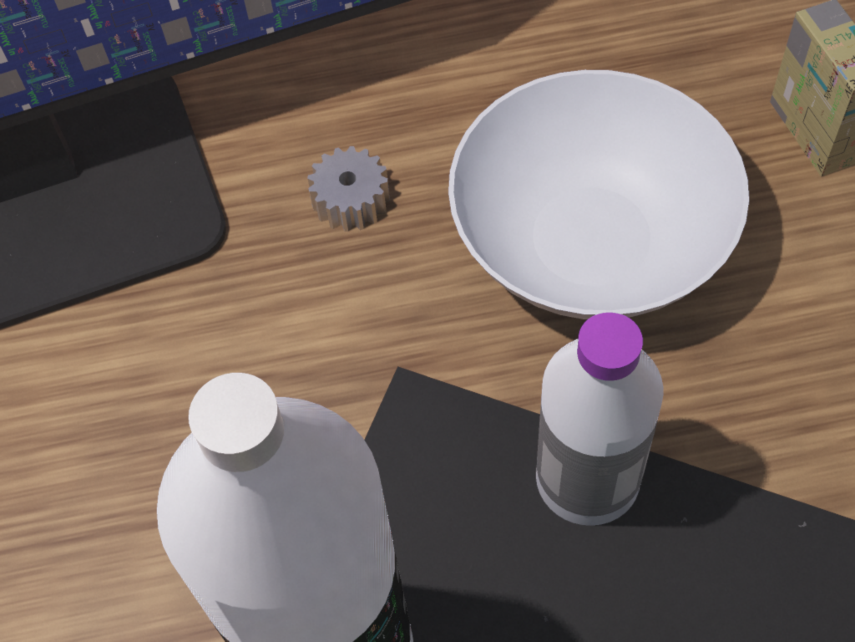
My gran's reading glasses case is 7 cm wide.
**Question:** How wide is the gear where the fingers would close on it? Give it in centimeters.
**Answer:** 5

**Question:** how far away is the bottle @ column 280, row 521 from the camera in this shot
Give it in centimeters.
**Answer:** 45

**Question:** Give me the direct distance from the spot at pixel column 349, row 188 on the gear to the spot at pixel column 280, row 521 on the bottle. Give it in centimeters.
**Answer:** 40

